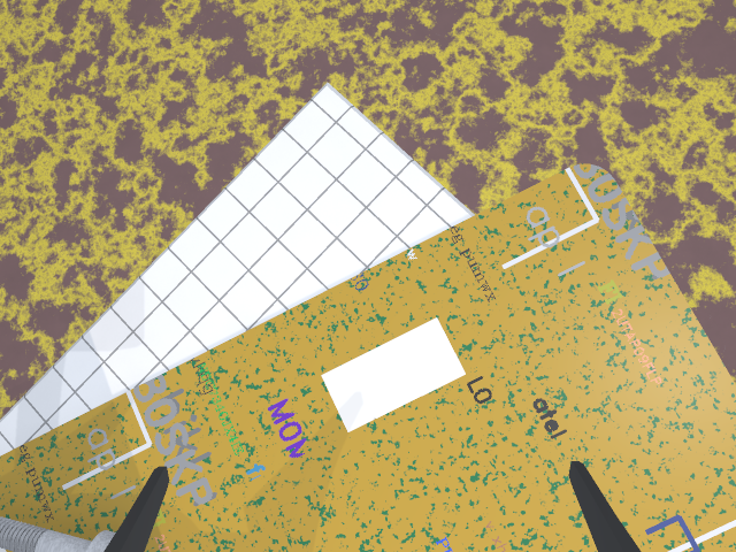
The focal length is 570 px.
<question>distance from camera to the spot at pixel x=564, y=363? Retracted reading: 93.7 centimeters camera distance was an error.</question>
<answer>24.6 centimeters</answer>
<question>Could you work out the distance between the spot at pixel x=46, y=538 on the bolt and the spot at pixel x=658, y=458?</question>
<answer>26.3 centimeters</answer>
